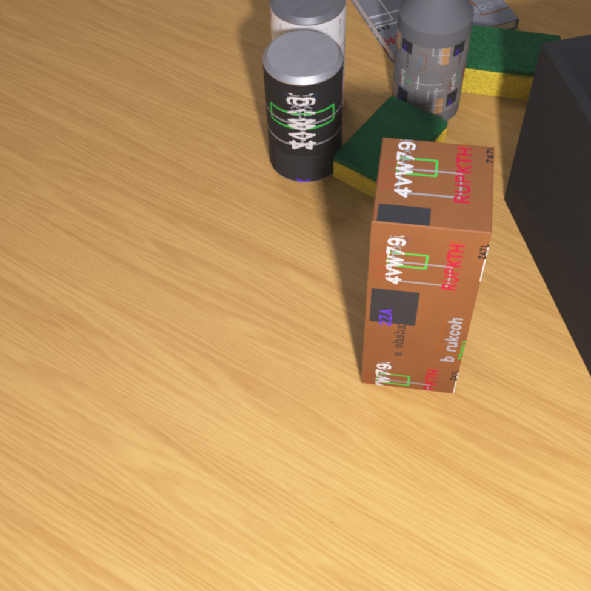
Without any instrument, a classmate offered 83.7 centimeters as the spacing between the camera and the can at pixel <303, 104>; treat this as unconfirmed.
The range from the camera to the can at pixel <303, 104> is 71.9 centimeters.
